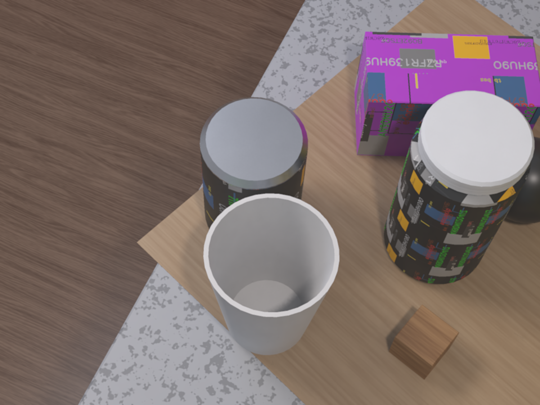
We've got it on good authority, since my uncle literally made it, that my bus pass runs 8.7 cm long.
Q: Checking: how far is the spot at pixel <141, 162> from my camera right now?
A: around 147.3 cm
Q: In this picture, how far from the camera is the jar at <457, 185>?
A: around 56.1 cm
